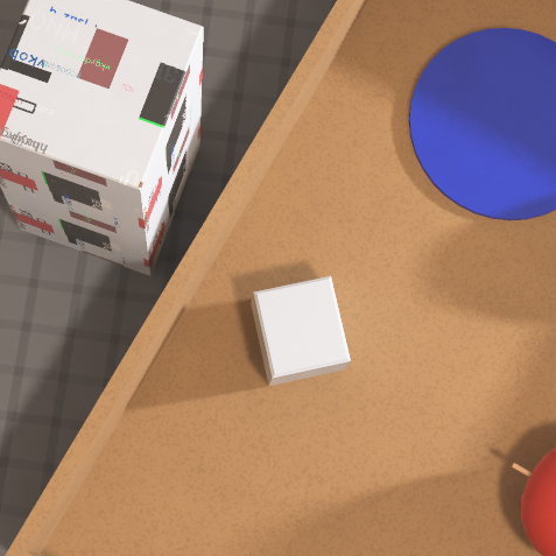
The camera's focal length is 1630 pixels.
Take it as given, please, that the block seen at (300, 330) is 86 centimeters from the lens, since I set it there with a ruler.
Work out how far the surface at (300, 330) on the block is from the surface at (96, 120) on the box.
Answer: I get 20.7 centimeters.
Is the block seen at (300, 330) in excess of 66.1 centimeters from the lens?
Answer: Yes
